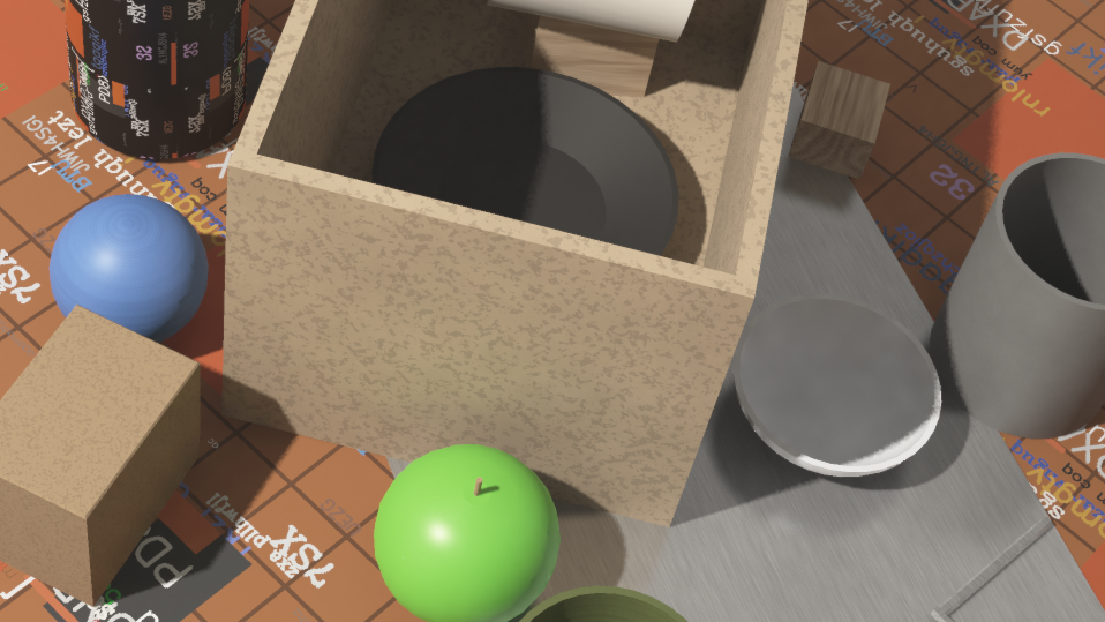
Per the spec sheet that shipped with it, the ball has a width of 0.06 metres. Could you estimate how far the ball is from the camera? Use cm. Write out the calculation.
Physical size ≈ 6.0 cm, as given
Edges: (55, 242), (205, 283)
Apparent size = √((205 - 55)² + (283 - 242)²) = 156 px
Focal length ≈ 2030 px
Depth = focal length · physical size / apparent size = 2030 · 6.0 / 156 = 78.1 cm
